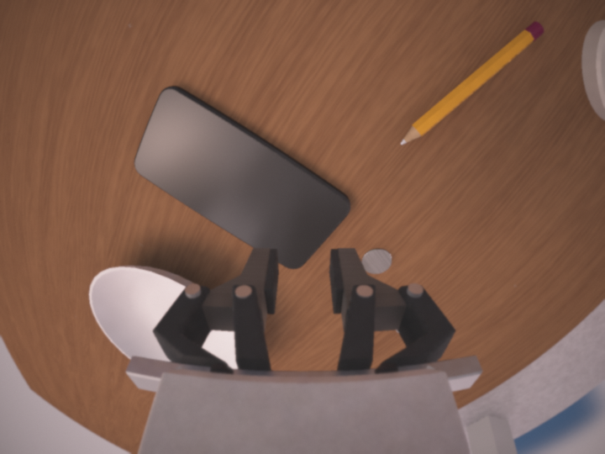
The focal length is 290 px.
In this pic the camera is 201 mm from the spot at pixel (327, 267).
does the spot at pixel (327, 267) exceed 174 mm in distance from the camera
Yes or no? Yes.
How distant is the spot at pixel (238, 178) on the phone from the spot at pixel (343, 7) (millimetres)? 112 mm.
